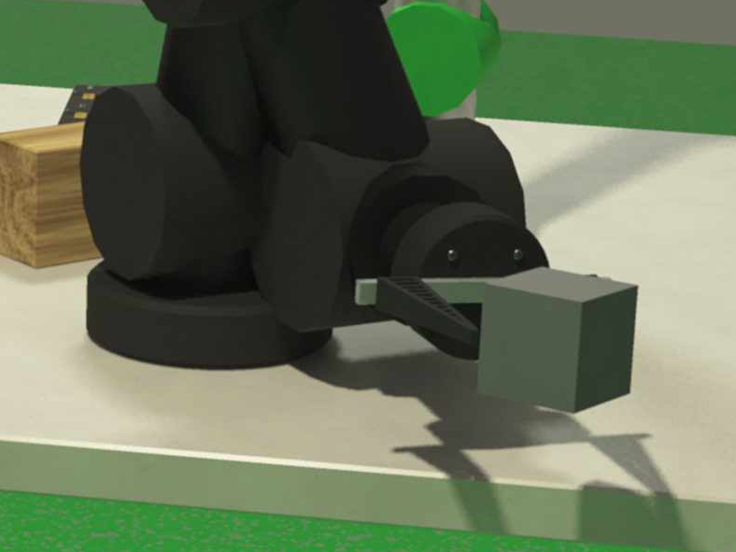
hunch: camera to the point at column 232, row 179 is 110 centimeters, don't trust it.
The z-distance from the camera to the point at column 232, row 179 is 161 centimeters.
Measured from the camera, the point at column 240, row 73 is 158 centimeters away.
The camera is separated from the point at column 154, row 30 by 601 centimeters.
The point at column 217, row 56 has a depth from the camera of 158 centimeters.
